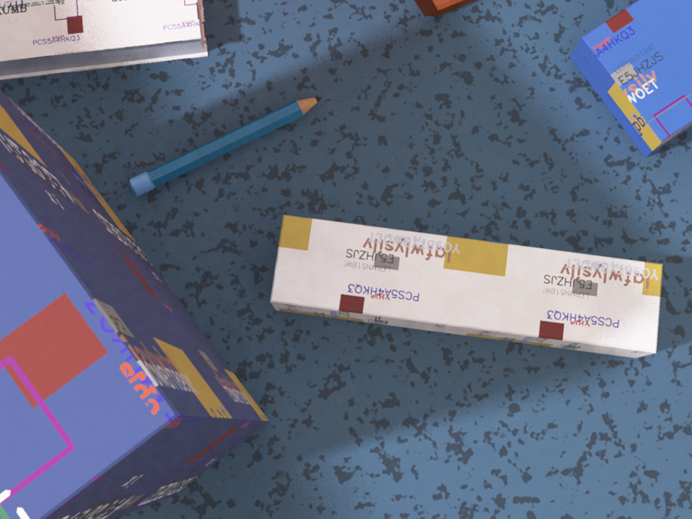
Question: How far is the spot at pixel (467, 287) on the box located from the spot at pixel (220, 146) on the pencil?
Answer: Approximately 6.1 inches.

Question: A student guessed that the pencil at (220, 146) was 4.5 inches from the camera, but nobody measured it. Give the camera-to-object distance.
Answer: Approximately 19.9 inches.

